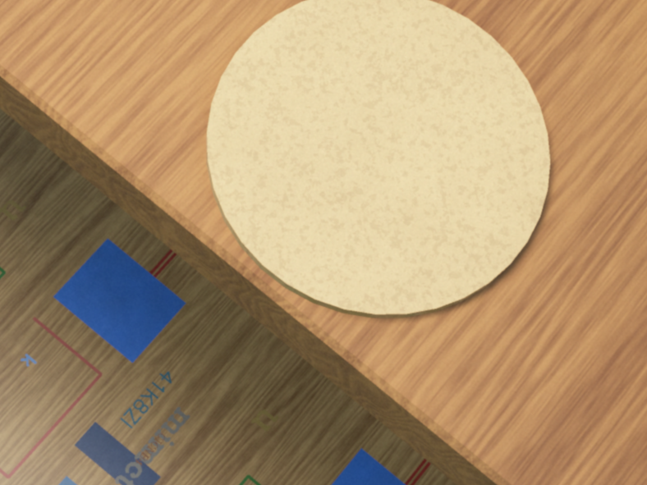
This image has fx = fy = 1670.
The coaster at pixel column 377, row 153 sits 461 mm from the camera.
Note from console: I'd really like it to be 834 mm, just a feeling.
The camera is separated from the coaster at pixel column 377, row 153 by 461 mm.
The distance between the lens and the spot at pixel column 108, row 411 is 1159 mm.
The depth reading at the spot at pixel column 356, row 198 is 456 mm.
